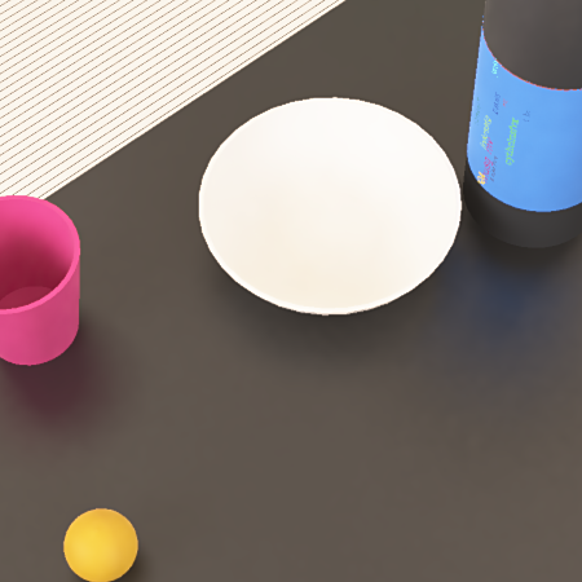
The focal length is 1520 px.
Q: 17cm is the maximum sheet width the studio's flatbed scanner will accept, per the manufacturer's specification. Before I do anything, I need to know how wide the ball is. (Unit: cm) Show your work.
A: Depth: about 81.5 cm
Opposite edges: (74, 571), (125, 520)
Size in the image = sqrt((125 - 74)^2 + (571 - 520)^2) = 72 px
True size = depth * size in the image / focal length = 81.5 * 72 / 1520 = 3.9 cm
